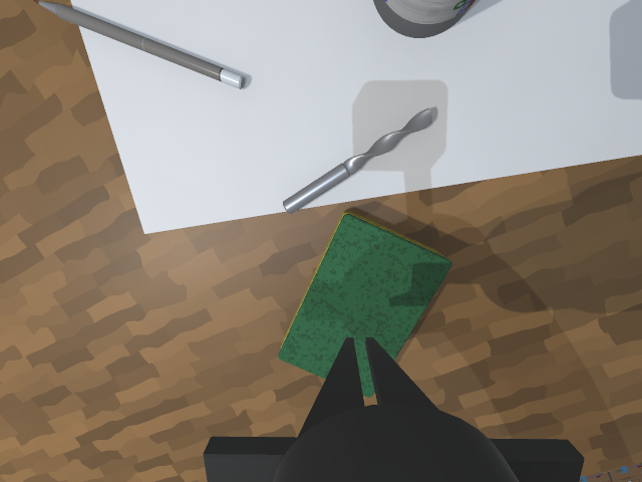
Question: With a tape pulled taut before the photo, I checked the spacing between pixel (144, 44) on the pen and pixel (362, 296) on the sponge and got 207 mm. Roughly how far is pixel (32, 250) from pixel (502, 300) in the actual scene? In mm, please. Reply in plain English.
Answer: Measured in 3D, the distance from pixel (32, 250) to pixel (502, 300) is 364 mm.

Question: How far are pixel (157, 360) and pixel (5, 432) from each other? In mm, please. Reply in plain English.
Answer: A string stretched from pixel (157, 360) to pixel (5, 432) would measure 191 mm.

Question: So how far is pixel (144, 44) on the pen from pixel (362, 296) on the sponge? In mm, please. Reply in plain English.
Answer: Pixel (144, 44) on the pen and pixel (362, 296) on the sponge are 207 mm apart.

